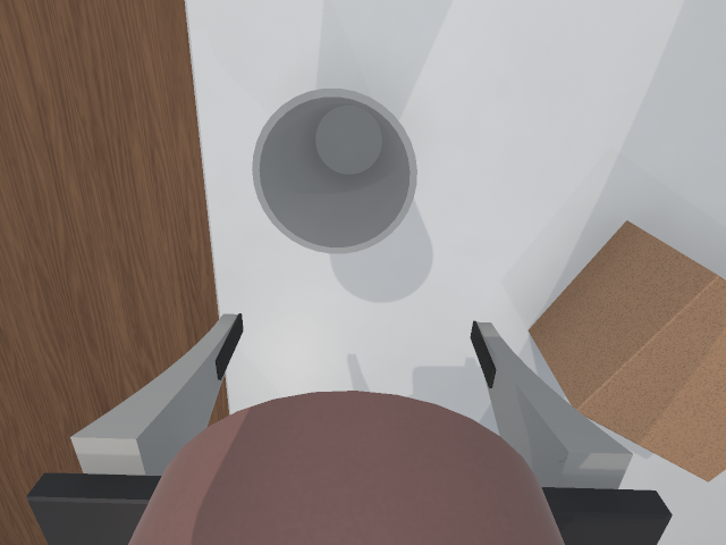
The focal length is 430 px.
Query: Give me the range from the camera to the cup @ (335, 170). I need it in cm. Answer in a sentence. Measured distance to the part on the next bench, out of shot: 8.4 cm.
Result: It's about 27.7 cm away.
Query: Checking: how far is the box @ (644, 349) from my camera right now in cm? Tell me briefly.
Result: Somewhere near 23 cm.
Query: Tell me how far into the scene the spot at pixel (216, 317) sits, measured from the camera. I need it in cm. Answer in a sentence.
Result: I'd say 105.6 cm.
